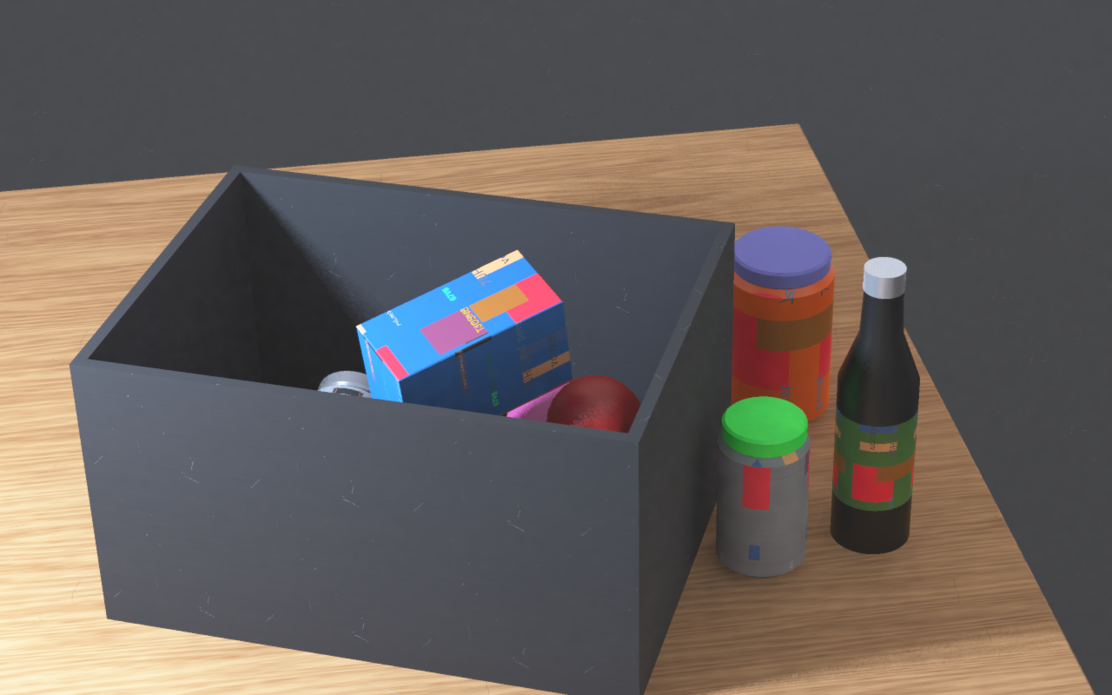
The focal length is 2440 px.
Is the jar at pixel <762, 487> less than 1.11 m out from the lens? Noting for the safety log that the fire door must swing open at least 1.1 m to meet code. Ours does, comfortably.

No

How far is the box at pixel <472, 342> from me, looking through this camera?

About 1.65 m.

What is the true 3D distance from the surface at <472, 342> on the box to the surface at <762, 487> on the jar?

It comes to 0.25 m.

